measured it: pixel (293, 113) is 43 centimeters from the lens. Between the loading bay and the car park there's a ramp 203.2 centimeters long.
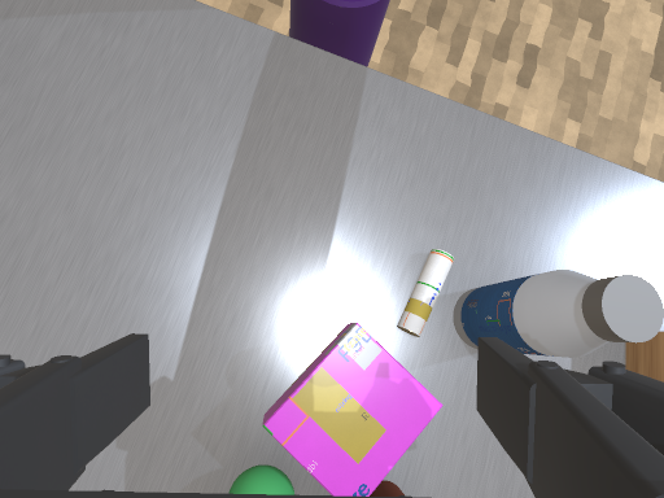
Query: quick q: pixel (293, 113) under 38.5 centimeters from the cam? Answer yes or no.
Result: No
